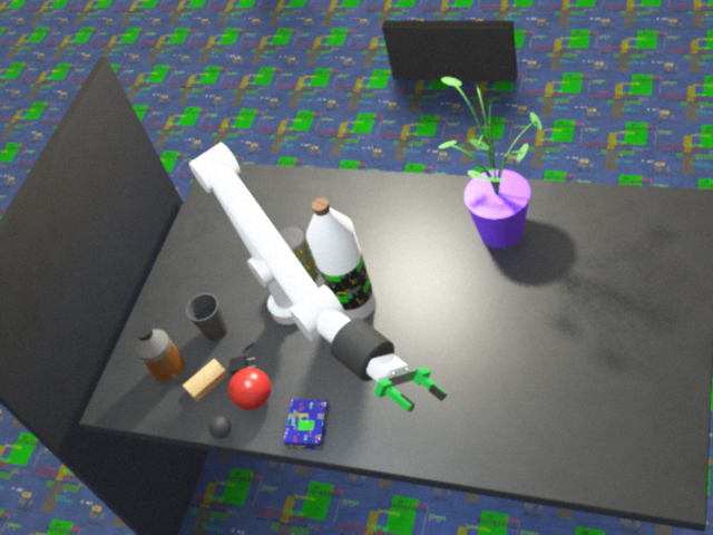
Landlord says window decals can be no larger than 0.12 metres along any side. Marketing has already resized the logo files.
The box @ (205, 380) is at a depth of 1.8 metres.
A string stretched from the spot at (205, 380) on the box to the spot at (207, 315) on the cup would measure 0.15 metres.
